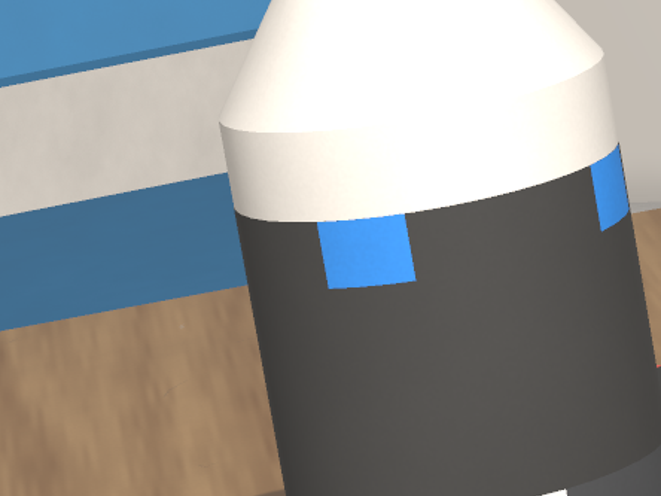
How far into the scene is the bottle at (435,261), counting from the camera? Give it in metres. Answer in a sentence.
I'd estimate 0.99 meters.
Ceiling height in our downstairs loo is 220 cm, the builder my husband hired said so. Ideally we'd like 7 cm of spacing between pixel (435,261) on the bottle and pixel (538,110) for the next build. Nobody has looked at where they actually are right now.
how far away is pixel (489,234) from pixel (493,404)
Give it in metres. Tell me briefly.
Approximately 0.03 meters.
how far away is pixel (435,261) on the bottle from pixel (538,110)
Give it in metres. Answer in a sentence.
The distance is about 0.032 meters.
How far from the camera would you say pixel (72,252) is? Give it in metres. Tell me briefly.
Close to 2.528 meters.
